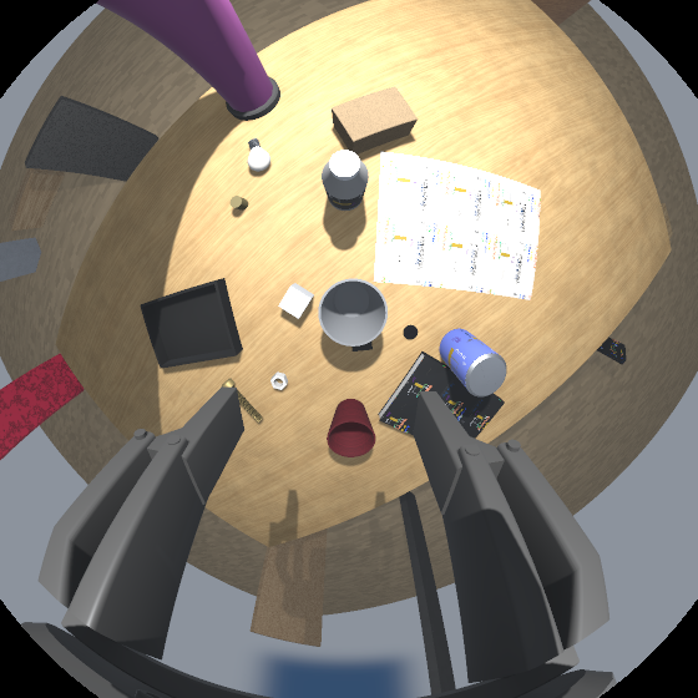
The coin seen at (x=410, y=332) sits 427 mm from the camera.
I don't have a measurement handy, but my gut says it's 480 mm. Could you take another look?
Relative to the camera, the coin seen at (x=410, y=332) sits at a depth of 427 mm.
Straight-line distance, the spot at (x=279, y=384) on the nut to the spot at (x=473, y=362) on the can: 316 mm.
